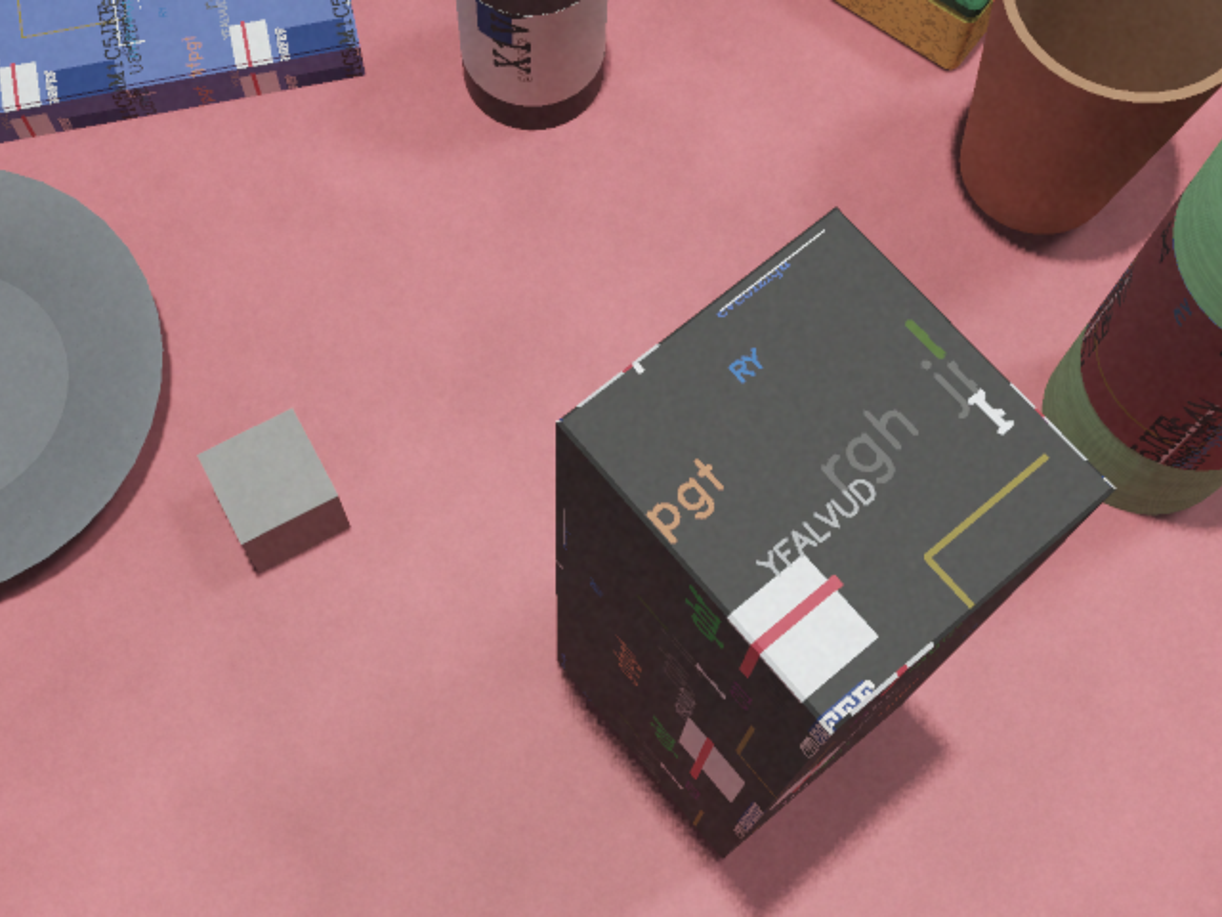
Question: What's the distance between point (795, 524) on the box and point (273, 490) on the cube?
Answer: 21.4 centimeters

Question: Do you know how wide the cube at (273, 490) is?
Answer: 2.9 centimeters

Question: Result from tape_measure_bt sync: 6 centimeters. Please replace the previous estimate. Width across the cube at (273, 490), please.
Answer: 6 centimeters

